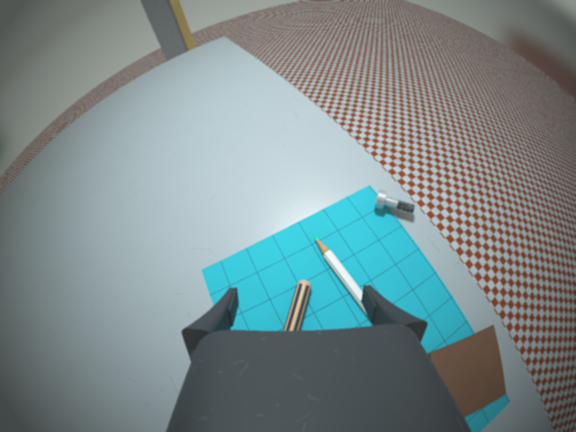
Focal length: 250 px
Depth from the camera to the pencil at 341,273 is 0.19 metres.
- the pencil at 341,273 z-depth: 0.19 metres
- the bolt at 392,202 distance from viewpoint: 0.21 metres
